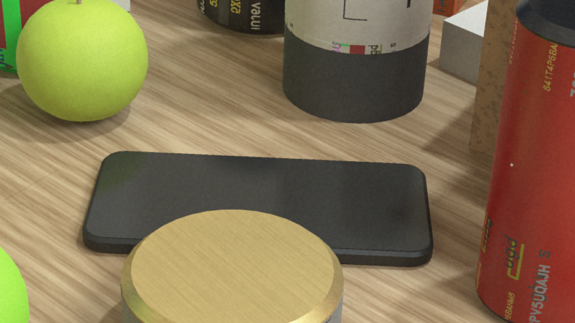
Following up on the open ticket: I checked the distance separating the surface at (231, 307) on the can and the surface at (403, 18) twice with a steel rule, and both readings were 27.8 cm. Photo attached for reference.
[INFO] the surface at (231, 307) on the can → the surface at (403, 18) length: 27.8 cm
